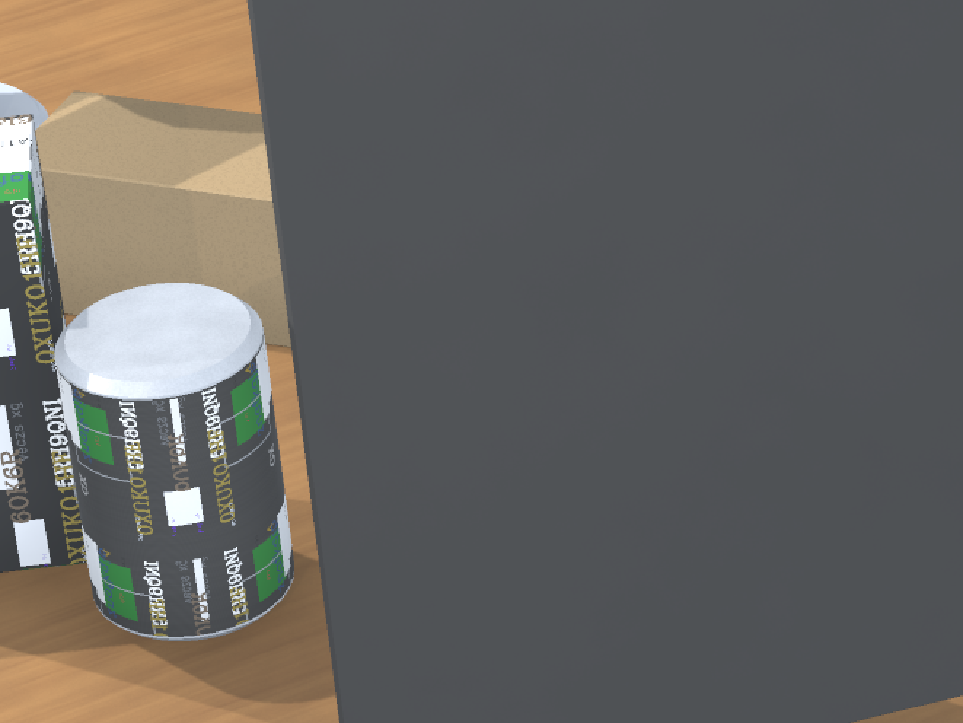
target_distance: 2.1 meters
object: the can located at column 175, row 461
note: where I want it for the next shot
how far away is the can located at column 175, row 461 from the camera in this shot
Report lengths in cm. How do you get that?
True span: about 12.7 cm
Endpoints: (149, 284), (204, 639)
Span in the image = sqrt((204 - 149)^2 + (639 - 284)^2) = 359 px
Focal length: about 4130 px
Distance from the camera = focal length * true span / span in the image = 4130 * 12.7 / 359 = 146.1 cm
